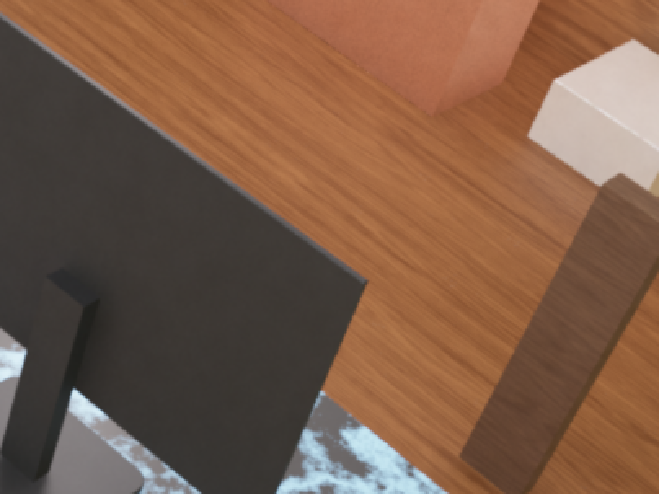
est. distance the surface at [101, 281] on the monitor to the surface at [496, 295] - 235 cm
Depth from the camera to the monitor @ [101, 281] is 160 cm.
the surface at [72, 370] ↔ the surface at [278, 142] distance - 244 cm
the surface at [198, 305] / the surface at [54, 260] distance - 19 cm
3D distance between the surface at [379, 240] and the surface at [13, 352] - 203 cm
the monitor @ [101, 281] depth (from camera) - 160 cm
